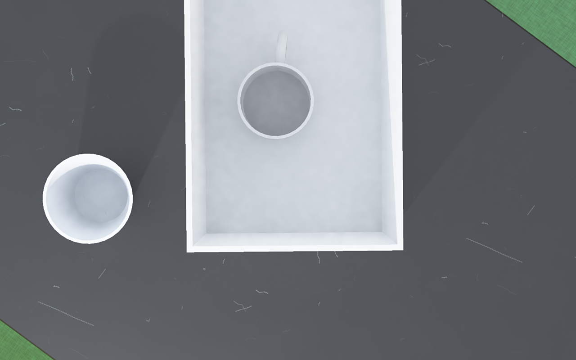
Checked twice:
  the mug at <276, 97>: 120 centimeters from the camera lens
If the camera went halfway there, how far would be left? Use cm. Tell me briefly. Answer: Going by the figure you gave, it's 60 centimeters.
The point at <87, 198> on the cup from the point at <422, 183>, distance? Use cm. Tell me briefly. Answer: It comes to 29 centimeters.
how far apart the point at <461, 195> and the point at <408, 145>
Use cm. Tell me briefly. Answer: I get 6 centimeters.
